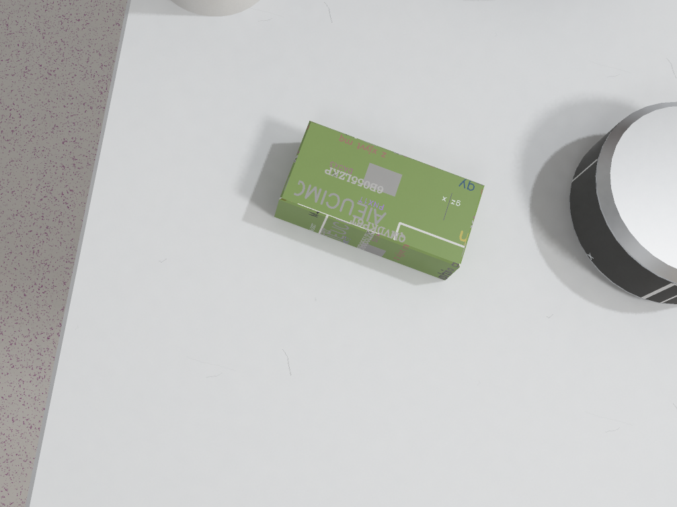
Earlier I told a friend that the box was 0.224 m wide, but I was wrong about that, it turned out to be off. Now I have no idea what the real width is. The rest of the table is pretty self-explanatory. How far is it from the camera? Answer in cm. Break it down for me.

Real size ≈ 4.3 cm
Endpoints: (363, 249), (399, 153)
Size in the image = √((399 − 363)² + (249 − 153)²) = 103 px
Focal length ≈ 840 px
Depth = focal length × real size ÷ size in the image = 840 × 4.3 ÷ 103 = 35.1 cm
